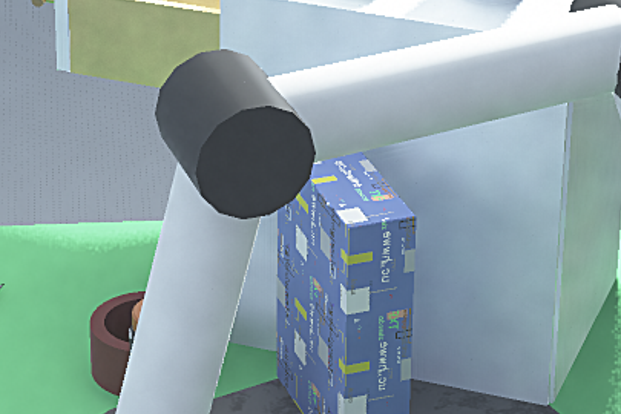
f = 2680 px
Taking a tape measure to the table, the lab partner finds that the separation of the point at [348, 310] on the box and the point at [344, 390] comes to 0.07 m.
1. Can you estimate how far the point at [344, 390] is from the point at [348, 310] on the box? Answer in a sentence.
Between the point at [348, 310] on the box and the point at [344, 390], the distance is 0.07 m.
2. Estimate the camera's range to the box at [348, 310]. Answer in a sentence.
The box at [348, 310] has a depth from the camera of 1.98 m.
